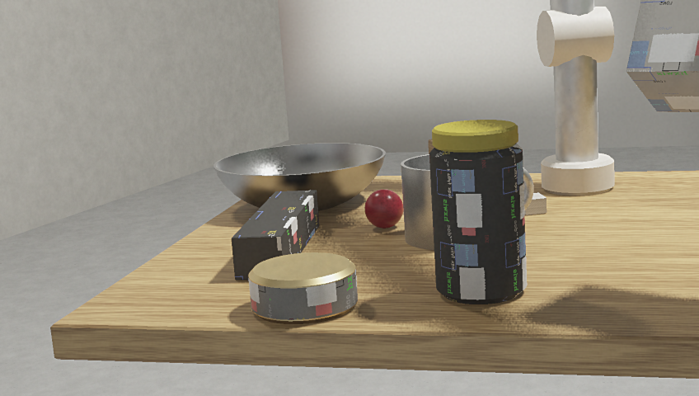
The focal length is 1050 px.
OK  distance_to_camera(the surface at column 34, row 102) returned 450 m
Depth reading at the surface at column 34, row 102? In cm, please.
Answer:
Roughly 446.6 centimeters. The 450 m figure must have the wrong number or unit.
